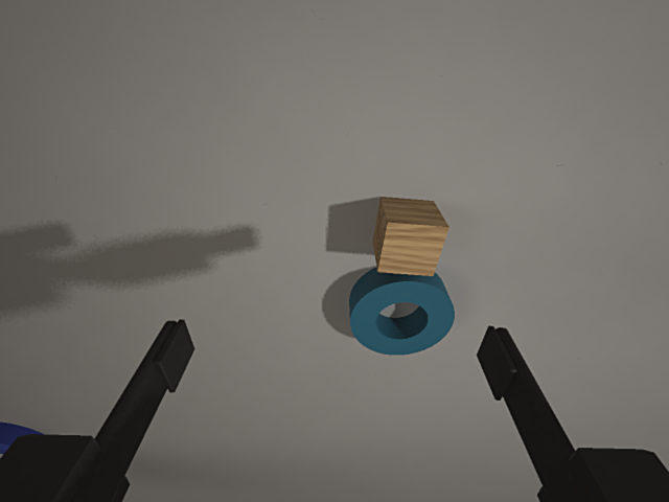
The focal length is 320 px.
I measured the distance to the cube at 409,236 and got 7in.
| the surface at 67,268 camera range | 9in |
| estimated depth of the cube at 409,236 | 7in |
